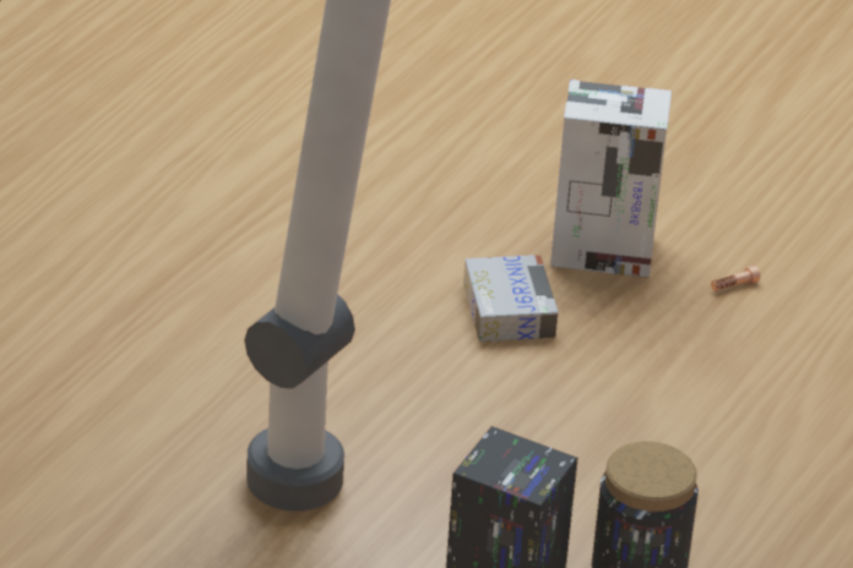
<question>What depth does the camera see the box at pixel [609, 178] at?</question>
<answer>283 cm, roughly.</answer>
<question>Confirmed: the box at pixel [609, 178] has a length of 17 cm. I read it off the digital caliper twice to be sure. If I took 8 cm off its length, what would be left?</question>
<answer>It works out to 9 cm.</answer>
